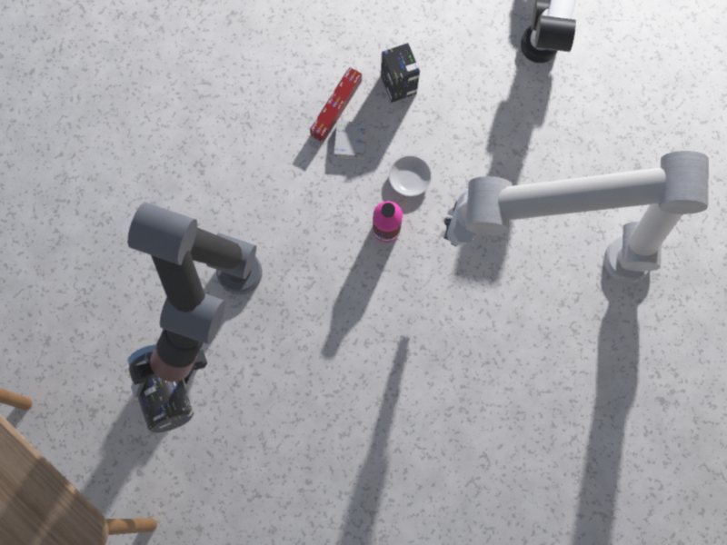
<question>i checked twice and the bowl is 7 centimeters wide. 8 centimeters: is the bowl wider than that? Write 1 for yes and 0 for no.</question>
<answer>0</answer>
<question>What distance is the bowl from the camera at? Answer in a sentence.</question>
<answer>The z-distance from the camera to the bowl is 167 centimeters.</answer>
